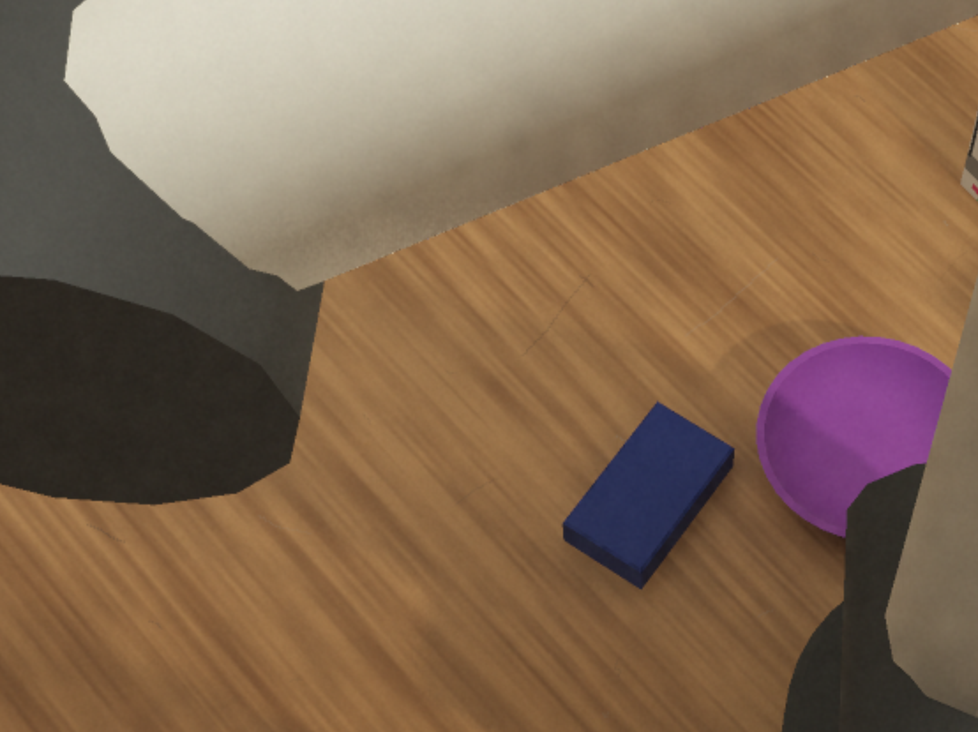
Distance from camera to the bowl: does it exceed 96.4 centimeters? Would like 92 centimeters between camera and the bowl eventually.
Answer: no
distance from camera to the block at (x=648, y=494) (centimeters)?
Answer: 76.5
